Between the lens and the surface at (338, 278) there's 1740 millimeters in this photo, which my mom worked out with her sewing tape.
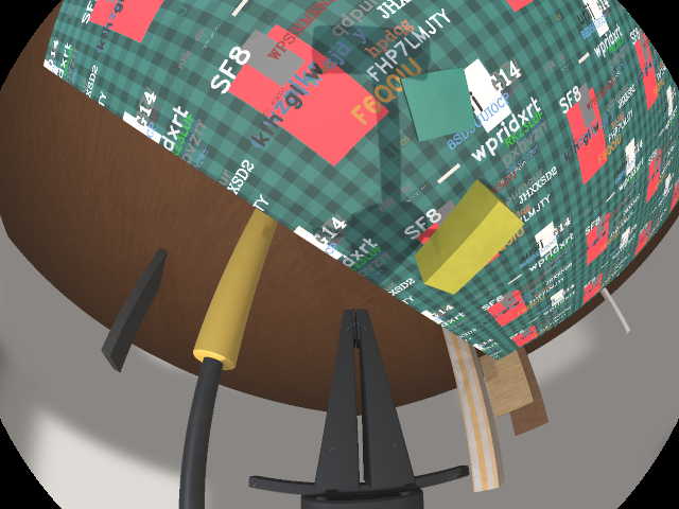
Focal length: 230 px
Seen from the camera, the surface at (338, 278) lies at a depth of 1740 millimeters.
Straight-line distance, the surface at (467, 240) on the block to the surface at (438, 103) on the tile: 123 millimeters.
